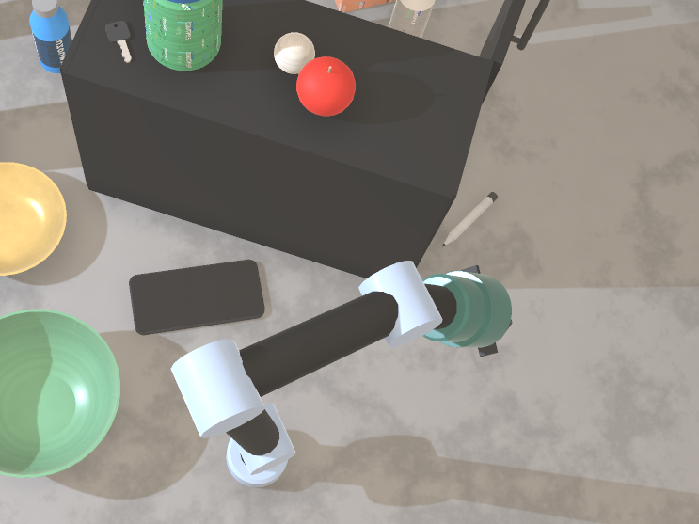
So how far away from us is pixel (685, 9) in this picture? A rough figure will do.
158 cm
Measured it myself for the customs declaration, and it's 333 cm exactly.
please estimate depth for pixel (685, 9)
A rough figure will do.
333 cm
